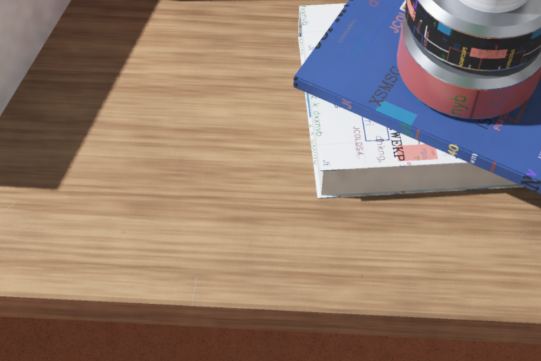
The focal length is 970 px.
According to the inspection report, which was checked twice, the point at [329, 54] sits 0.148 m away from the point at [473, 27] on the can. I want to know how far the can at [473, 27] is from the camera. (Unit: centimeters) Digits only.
70.7
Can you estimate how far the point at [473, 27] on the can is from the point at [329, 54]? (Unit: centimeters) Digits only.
14.8
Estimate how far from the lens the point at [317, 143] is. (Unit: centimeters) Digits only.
78
